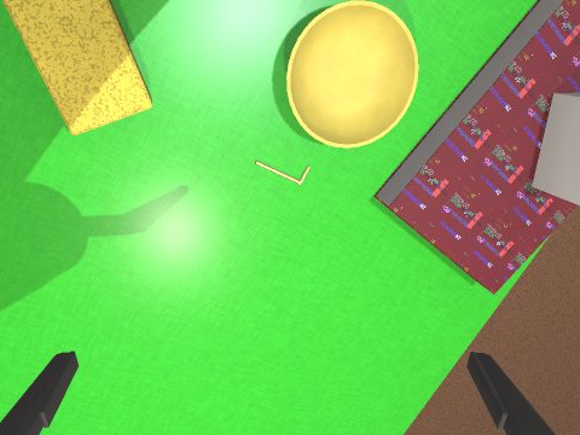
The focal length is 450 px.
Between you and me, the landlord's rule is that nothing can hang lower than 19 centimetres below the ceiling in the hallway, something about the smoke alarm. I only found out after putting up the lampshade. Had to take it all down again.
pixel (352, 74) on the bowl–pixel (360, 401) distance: 36 centimetres
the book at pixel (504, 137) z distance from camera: 40.7 centimetres
